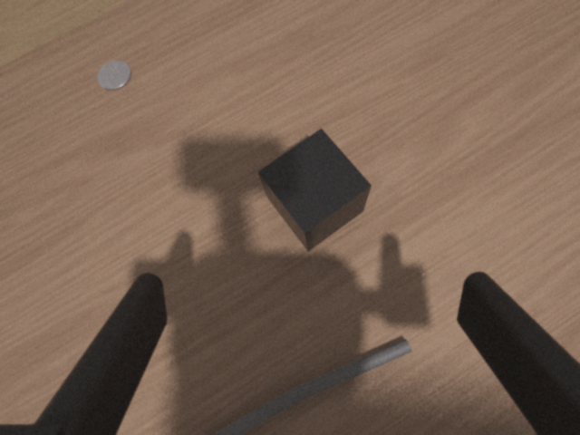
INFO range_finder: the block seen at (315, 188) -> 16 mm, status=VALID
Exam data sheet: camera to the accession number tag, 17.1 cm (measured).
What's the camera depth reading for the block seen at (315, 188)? 16 mm can't be right. It looks like about 16.1 cm.
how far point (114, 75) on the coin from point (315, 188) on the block approx. 15.5 cm
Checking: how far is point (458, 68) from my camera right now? approx. 21.3 cm
